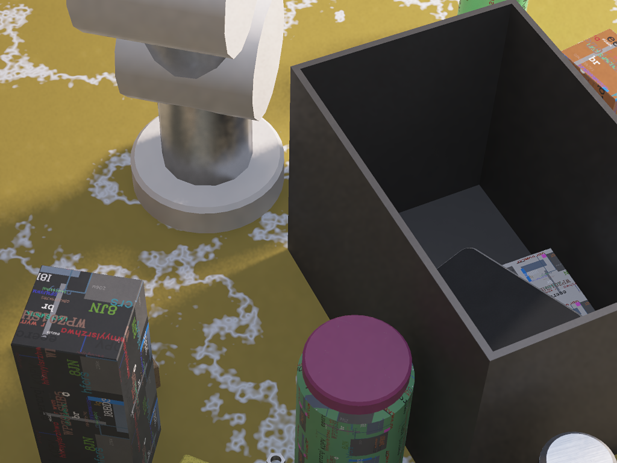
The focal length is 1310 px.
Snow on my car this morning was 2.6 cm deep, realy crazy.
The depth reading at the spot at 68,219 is 118.9 cm.
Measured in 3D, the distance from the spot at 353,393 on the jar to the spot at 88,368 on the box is 17.9 cm.
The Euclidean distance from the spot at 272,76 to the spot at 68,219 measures 23.2 cm.
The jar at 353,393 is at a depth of 89.3 cm.
